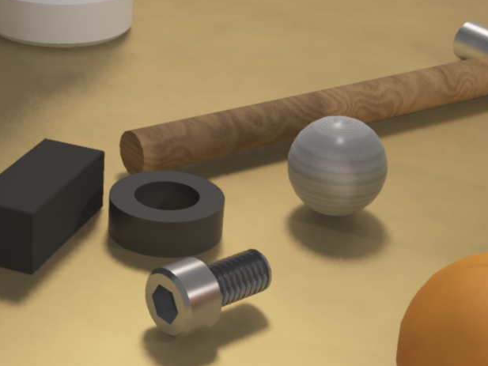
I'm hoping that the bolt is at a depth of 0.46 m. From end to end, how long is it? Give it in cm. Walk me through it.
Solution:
Distance ~ 56.1 cm
Endpoints: (148, 311), (268, 263)
Apparent size = sqrt((268 - 148)**2 + (311 - 263)**2) = 129 px
Focal length ~ 1300 px
Actual size = distance * apparent size / focal length = 56.1 * 129 / 1300 = 5.6 cm
